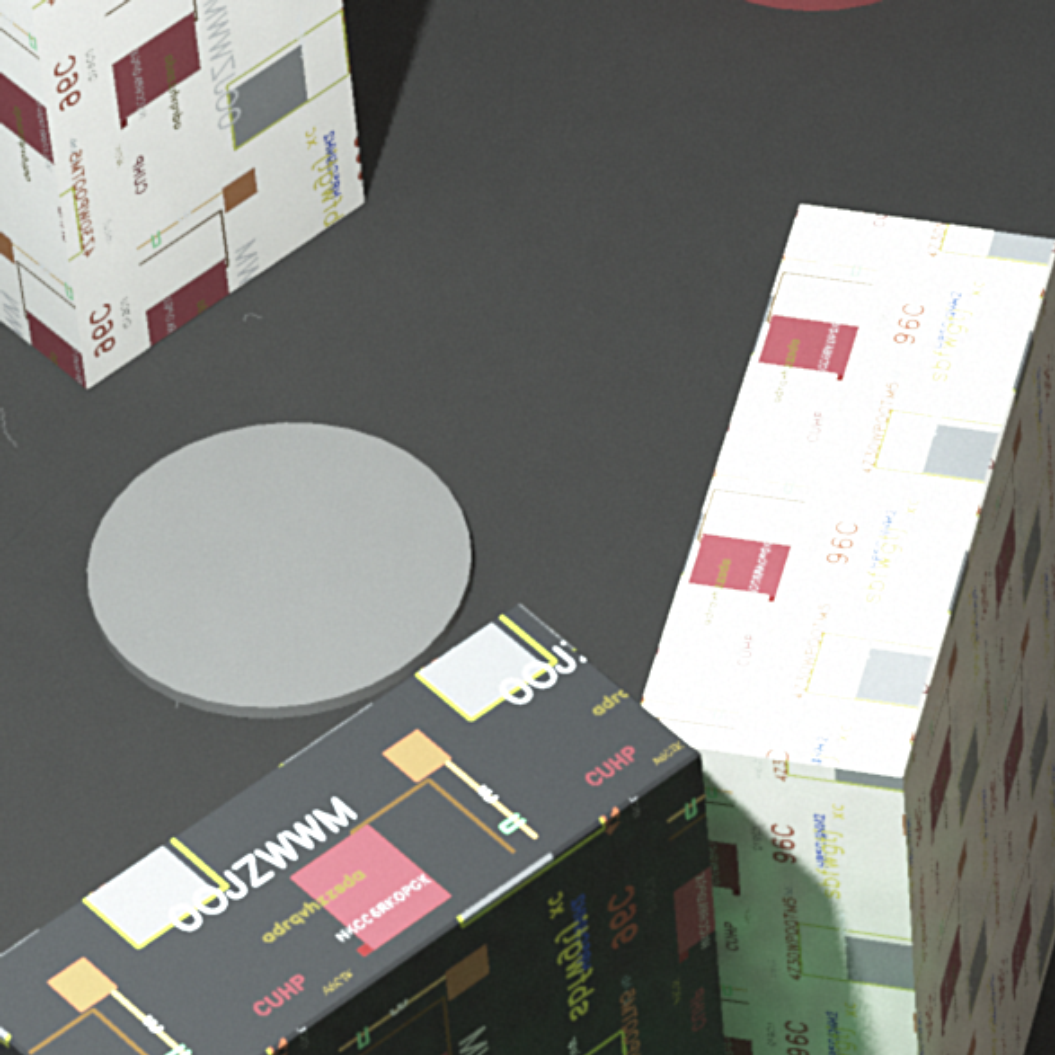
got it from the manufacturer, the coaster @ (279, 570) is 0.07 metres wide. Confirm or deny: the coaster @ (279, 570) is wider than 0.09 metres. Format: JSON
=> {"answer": false}
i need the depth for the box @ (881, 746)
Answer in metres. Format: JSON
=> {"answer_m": 1.56}
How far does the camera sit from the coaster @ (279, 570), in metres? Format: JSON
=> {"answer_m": 1.79}
